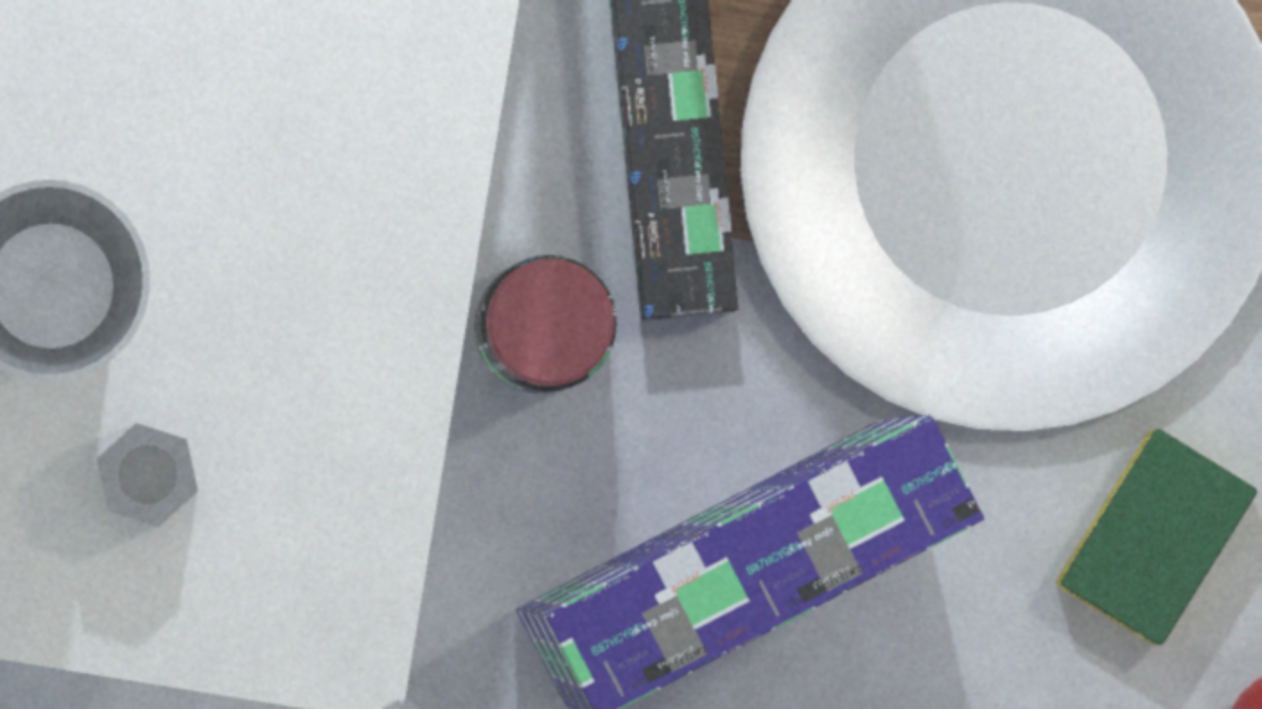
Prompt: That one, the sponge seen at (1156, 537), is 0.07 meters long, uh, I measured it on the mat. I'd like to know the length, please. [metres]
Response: The stated value is 0.07 meters.

